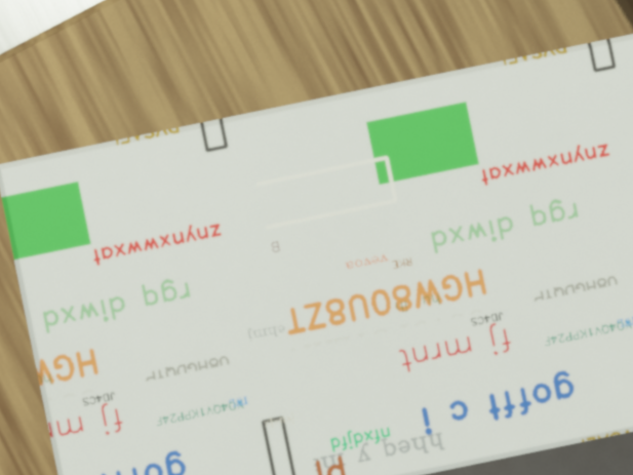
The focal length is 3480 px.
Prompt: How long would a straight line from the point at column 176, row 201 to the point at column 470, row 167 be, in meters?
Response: I'd say 0.043 metres.

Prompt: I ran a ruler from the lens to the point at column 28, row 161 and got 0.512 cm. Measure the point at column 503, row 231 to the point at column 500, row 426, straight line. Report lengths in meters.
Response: Approximately 0.029 metres.

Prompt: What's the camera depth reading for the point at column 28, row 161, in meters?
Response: I think there's been a mix-up: it looks like 0.512 metres, not 0.512 cm.

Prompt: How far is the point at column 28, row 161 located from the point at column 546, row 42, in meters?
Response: That's roughly 0.293 metres.

